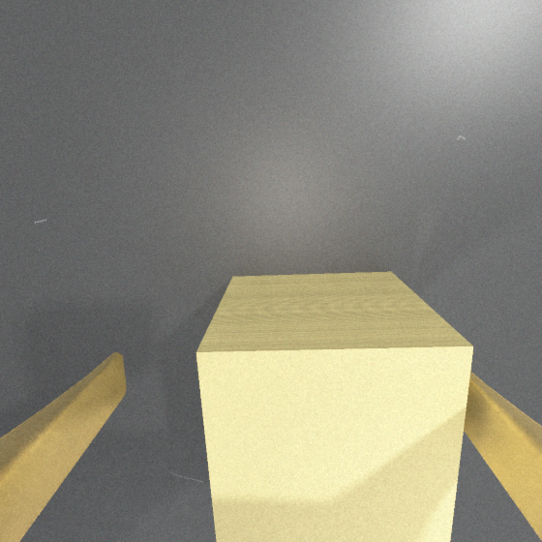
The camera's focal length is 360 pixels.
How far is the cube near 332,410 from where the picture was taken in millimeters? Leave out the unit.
81
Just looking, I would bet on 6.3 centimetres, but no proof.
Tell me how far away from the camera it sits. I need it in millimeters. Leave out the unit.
81
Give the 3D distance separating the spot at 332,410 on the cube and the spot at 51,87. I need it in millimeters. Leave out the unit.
134
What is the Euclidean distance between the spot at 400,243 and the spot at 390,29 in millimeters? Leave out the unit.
69
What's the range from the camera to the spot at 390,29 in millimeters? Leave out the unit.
112
